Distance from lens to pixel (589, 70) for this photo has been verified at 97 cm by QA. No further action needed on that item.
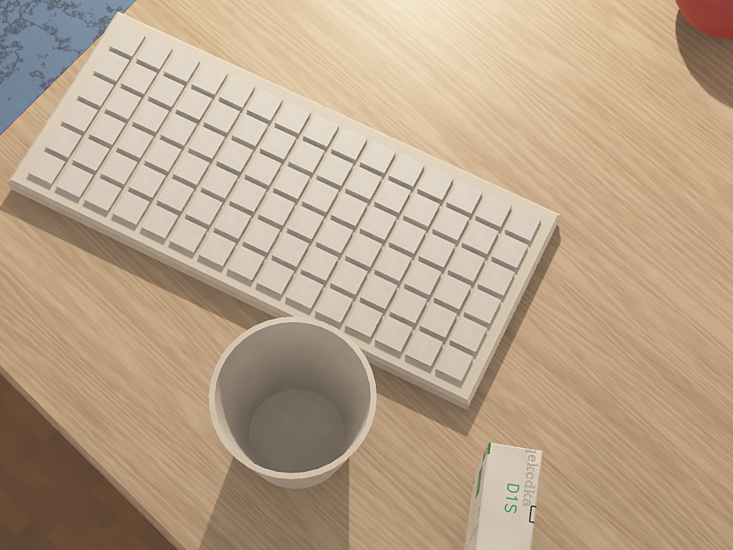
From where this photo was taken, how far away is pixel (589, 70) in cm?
97 cm.
